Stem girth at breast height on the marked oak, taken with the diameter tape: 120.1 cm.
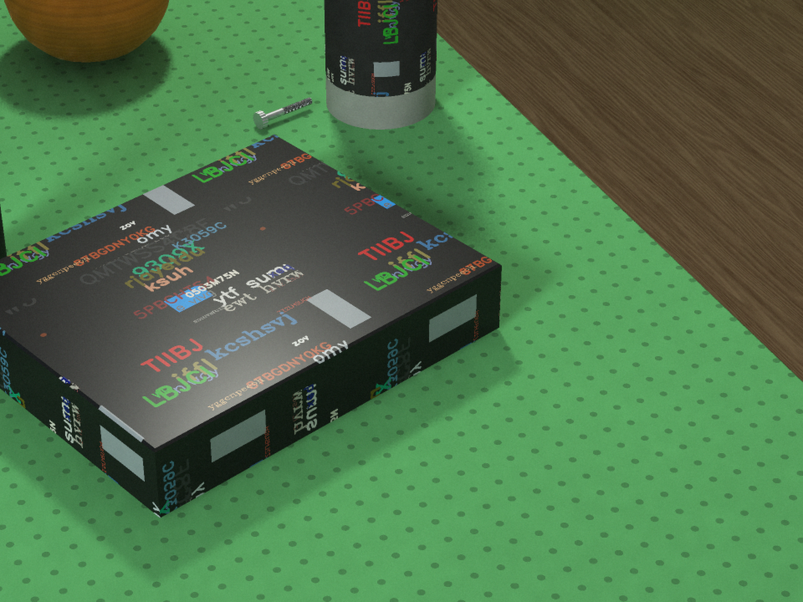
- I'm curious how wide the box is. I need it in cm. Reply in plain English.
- The span of the box from edge to edge is 15 cm.
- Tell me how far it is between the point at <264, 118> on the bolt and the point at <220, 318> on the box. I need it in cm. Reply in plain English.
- The point at <264, 118> on the bolt and the point at <220, 318> on the box are 17 cm apart.
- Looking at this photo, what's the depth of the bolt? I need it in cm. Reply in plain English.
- The z-distance from the camera to the bolt is 80.8 cm.
